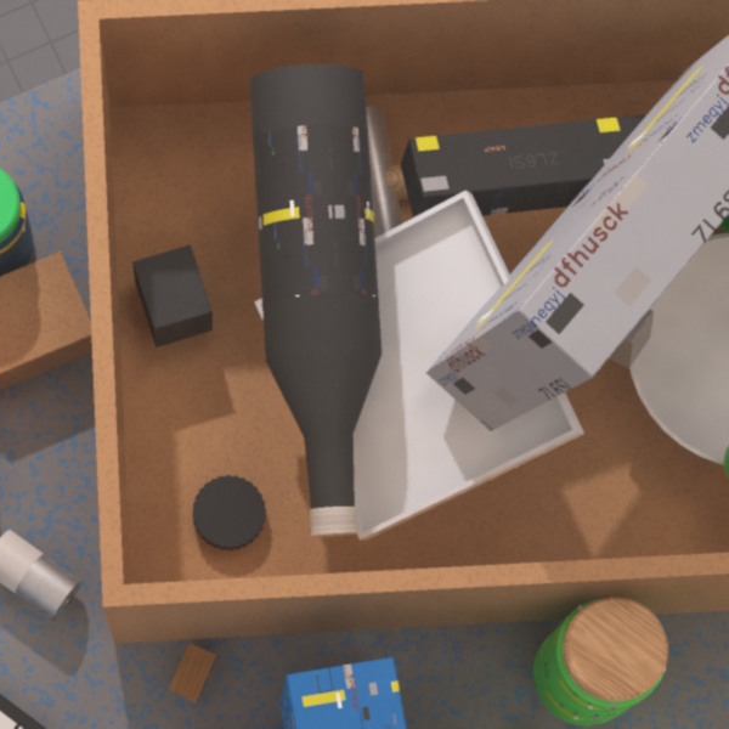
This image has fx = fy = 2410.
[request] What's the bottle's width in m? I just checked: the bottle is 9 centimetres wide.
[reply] 0.09 metres
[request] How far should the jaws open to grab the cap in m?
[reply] 0.06 metres
